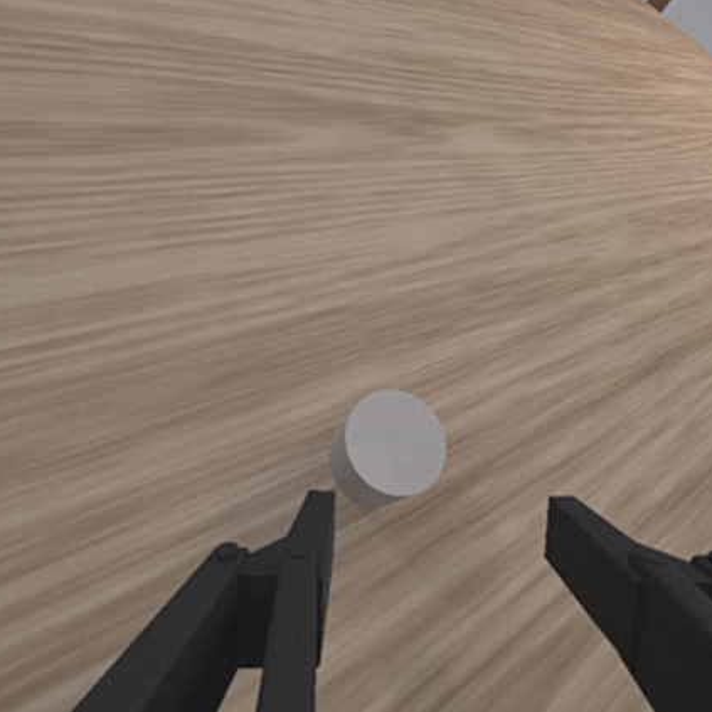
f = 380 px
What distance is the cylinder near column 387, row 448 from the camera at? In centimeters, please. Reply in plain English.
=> Approximately 13.3cm.
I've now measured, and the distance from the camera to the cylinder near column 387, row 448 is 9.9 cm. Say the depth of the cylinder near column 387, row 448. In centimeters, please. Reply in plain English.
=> It's 9.9cm.
